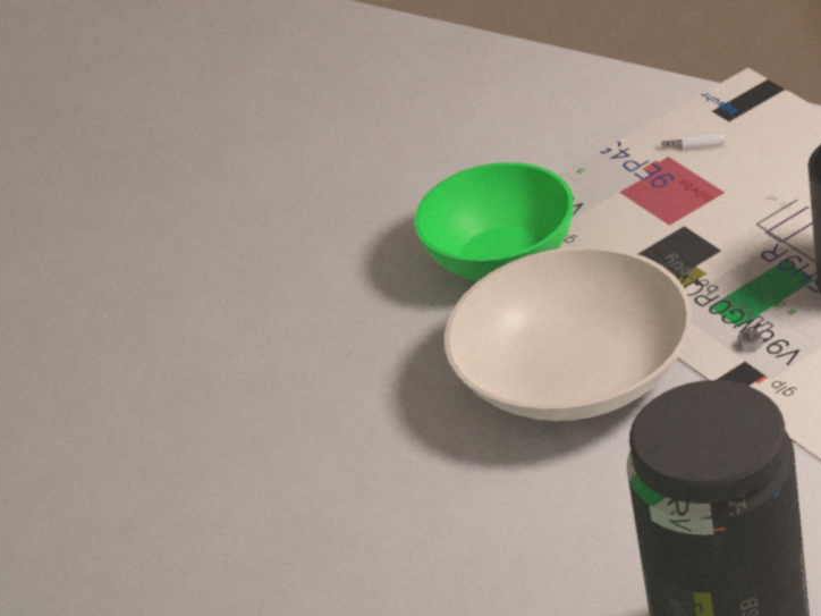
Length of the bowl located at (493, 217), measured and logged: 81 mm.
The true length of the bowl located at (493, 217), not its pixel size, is 81 mm.
